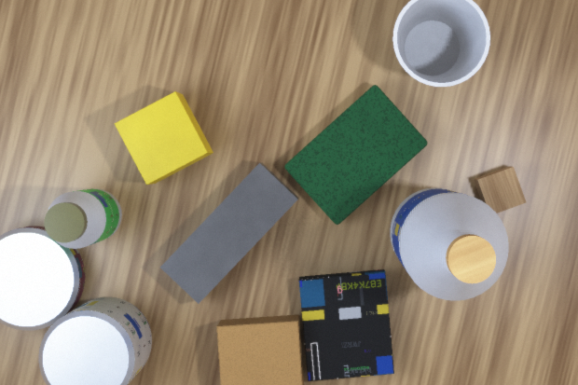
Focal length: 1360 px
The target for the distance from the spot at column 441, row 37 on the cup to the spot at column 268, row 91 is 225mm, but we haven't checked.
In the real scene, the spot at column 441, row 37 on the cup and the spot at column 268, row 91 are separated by 153mm, point to point.
